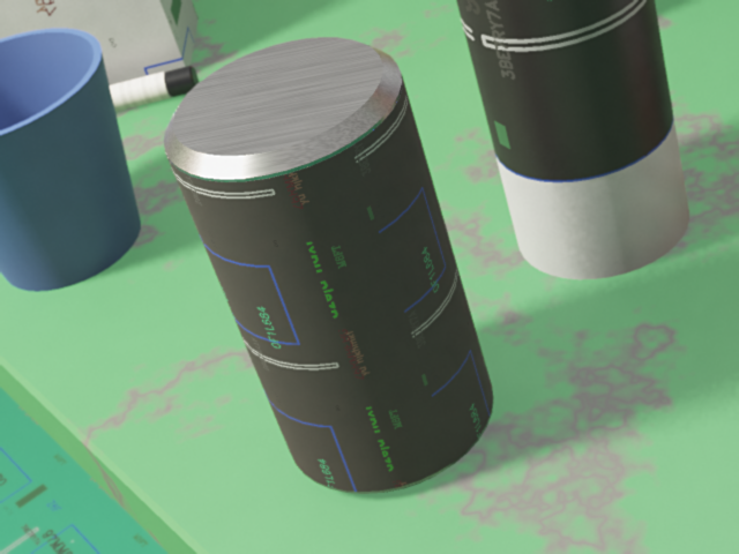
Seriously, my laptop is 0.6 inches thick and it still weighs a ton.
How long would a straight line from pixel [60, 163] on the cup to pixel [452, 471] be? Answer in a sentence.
They're about 7.8 inches apart.

